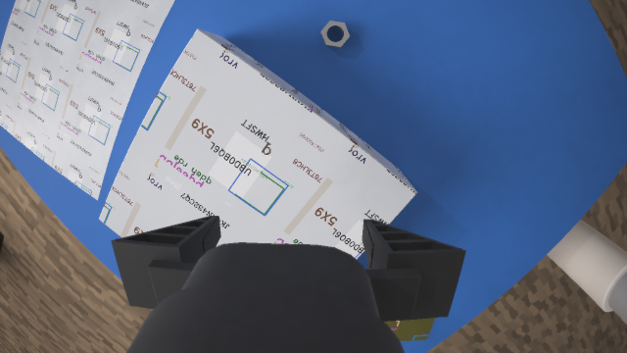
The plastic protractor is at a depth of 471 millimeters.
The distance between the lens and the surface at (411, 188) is 214 millimeters.
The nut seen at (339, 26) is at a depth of 227 millimeters.
